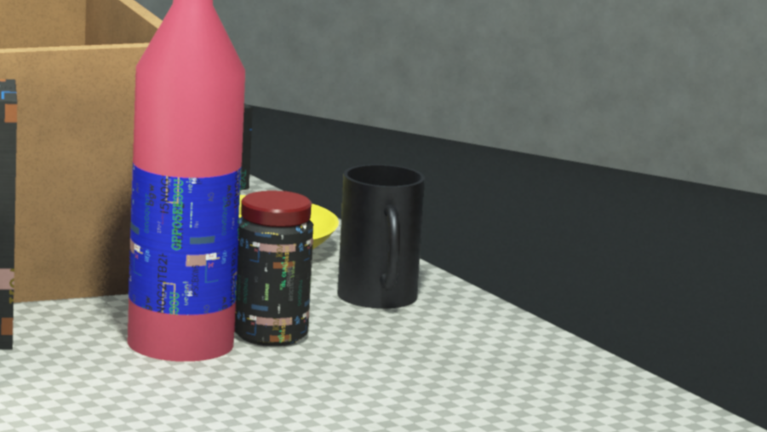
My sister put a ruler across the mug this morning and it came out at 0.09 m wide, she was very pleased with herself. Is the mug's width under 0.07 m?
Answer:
no
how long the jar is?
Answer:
0.17 m
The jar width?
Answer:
0.08 m
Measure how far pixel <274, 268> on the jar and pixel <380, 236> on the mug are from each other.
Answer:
0.19 m
